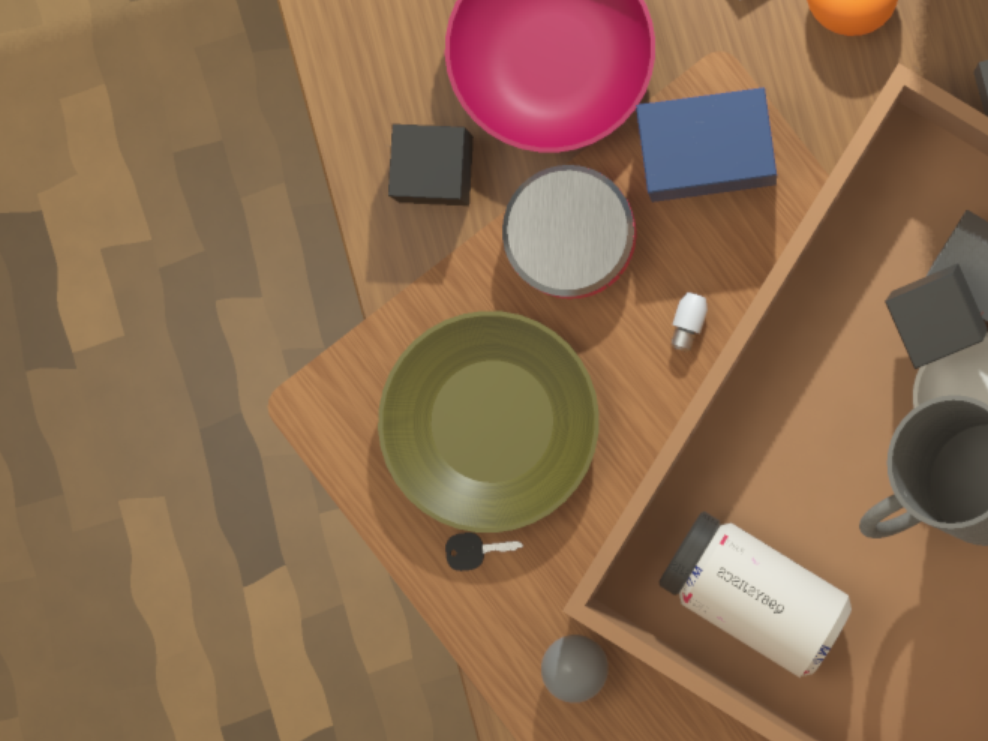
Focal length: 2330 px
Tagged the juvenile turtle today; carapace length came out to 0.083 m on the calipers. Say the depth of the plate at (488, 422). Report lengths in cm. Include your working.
True size ≈ 14.2 cm
Endpoints: (378, 421), (598, 421)
Apparent size = 598 - 378 = 220 px
Distance = focal length · true size / apparent size = 2330 · 14.2 / 220 = 150.4 cm
